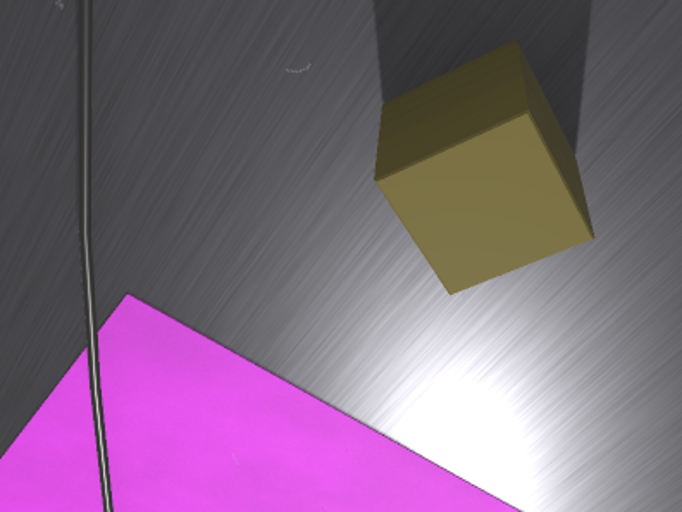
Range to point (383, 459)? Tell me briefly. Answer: Looks like 28.2 cm.
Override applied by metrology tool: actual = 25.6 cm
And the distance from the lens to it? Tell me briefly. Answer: The answer is 25.6 cm.
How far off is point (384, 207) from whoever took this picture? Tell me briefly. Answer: That's 20.5 cm.
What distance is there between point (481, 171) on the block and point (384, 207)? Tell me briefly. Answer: I get 4.6 cm.
